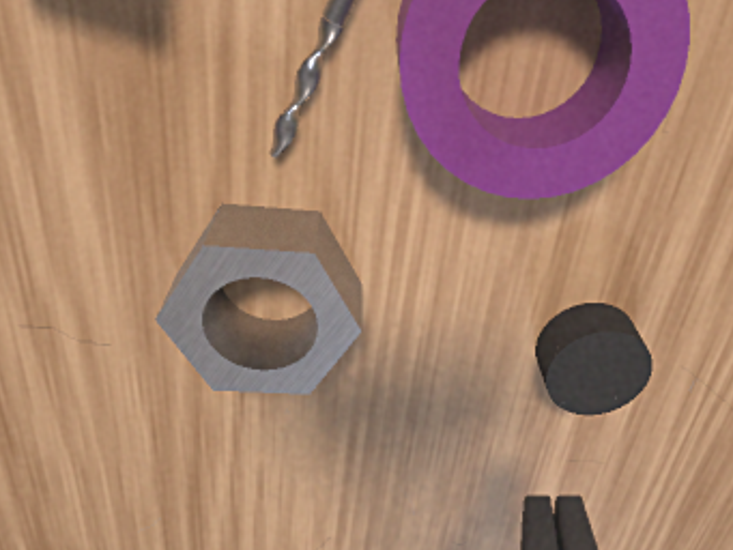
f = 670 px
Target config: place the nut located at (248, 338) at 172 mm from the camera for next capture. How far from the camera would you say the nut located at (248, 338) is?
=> Roughly 165 mm
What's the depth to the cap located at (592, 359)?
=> Roughly 163 mm
